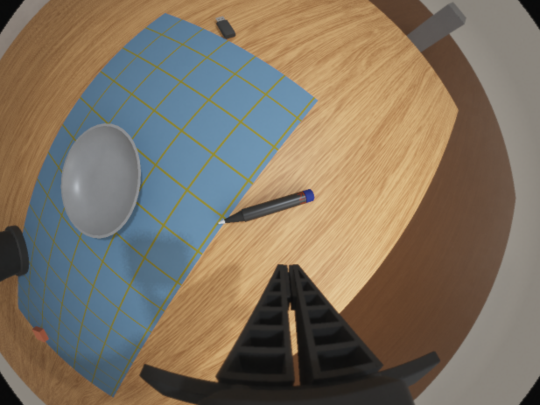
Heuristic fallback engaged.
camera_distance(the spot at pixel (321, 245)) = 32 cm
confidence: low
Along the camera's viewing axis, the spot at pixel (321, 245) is 22.9 cm out.
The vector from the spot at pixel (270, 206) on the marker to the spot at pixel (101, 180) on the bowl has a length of 20.4 cm.
